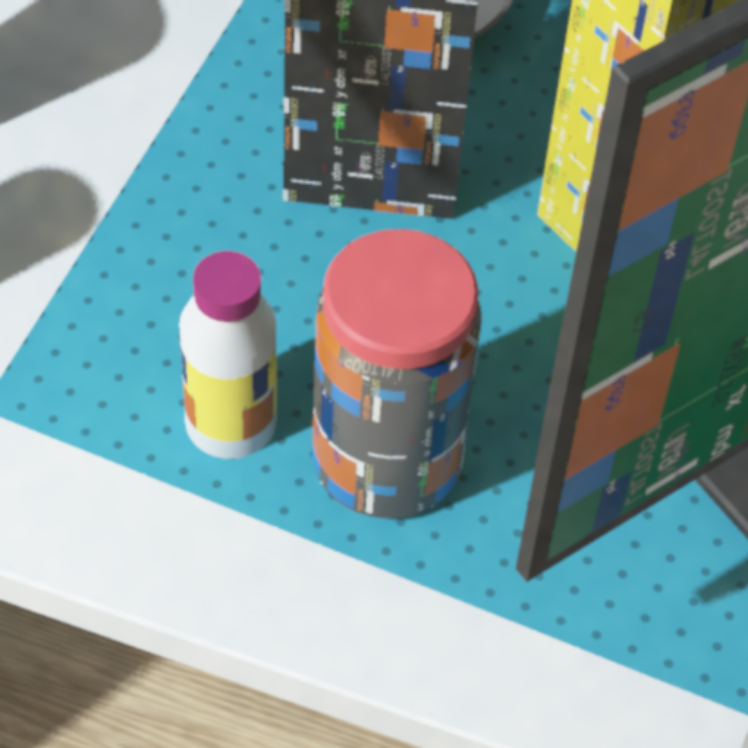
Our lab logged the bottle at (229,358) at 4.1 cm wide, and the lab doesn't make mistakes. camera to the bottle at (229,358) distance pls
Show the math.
Actual size = 4.1 cm (as stated)
Opposite edges: (182, 354), (276, 354)
Size in pixels = 276 − 182 = 94 px
Focal length ≈ 2190 px
Depth = focal length × actual size / size in pixels = 2190 × 4.1 / 94 = 95.5 cm
